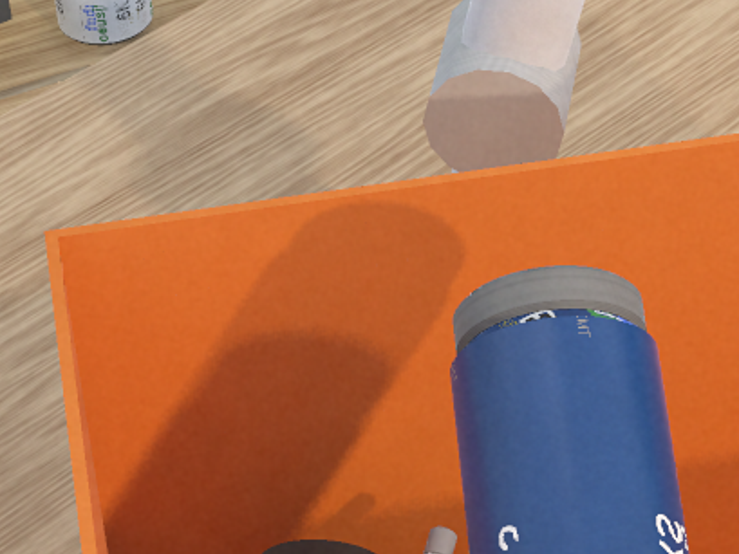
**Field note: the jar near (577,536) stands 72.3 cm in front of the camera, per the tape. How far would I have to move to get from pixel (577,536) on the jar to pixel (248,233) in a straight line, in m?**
0.202 meters

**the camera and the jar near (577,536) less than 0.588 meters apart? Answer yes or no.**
no

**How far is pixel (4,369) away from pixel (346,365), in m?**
0.268 meters

